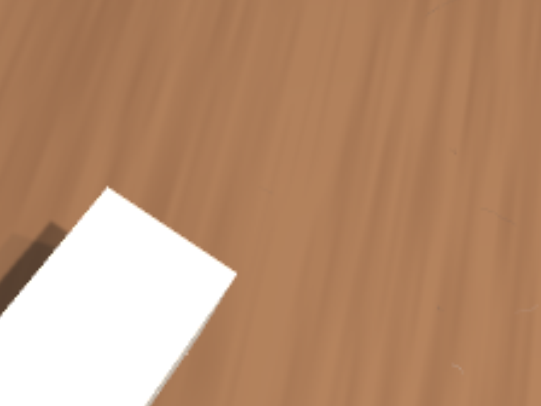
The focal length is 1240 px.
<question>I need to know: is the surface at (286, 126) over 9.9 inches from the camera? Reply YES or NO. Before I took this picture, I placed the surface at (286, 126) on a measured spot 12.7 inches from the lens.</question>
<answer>YES</answer>
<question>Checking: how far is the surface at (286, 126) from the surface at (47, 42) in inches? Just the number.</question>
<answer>2.6</answer>
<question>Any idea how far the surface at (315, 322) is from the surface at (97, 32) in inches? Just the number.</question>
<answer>3.7</answer>
